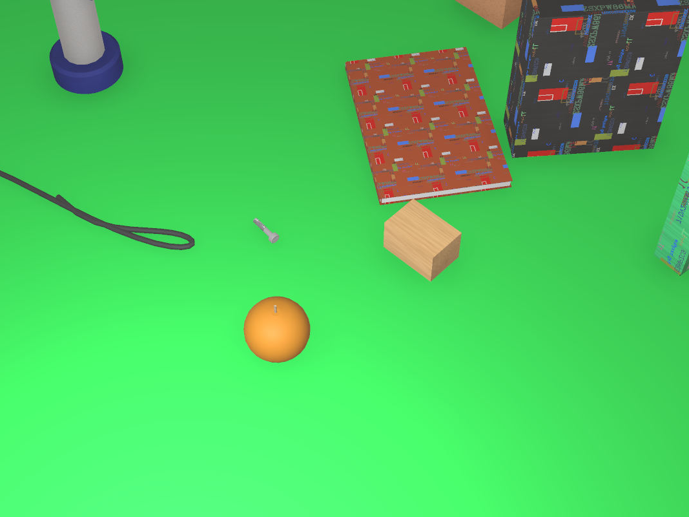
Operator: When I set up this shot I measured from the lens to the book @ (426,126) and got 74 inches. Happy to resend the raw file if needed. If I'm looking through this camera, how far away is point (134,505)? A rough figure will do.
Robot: Relative to the camera, point (134,505) sits at a depth of 59 inches.
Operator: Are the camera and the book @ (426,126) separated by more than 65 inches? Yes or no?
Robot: Yes
